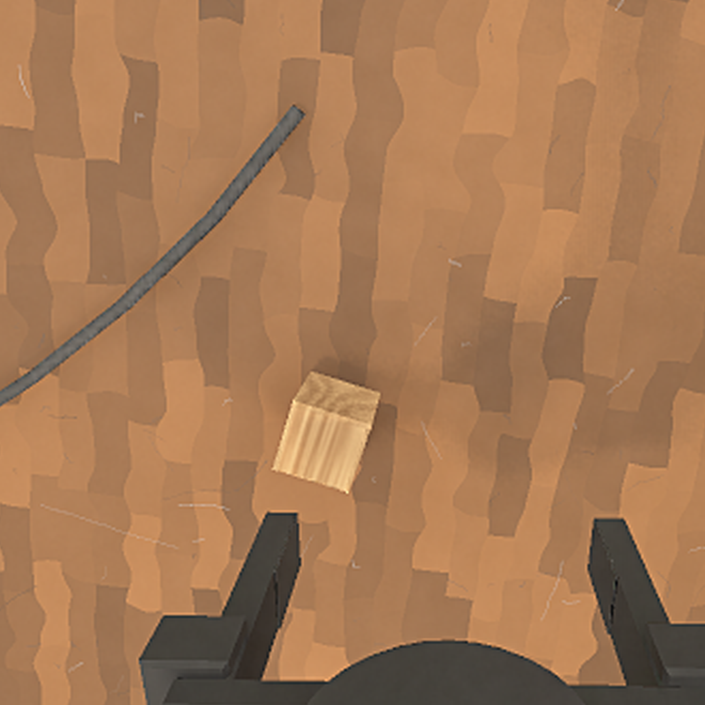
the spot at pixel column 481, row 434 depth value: 0.21 m
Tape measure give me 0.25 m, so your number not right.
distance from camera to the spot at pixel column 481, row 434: 0.25 m
